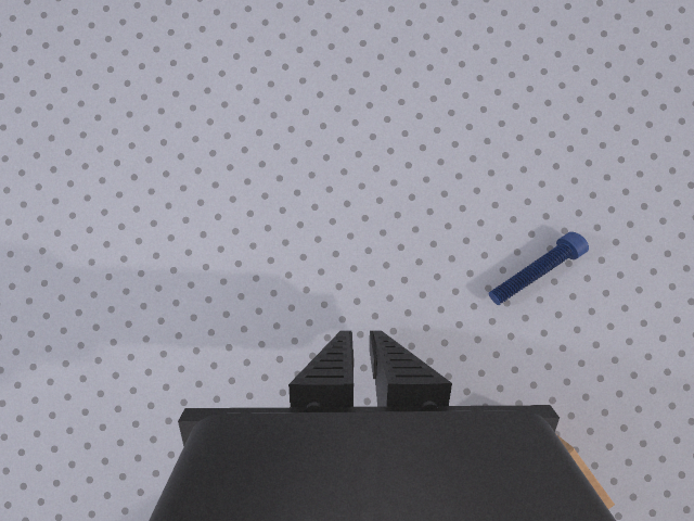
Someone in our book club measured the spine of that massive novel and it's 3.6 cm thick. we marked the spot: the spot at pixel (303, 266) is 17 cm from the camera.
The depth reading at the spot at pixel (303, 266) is 17 cm.
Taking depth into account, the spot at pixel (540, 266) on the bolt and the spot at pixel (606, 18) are 13.4 cm apart.
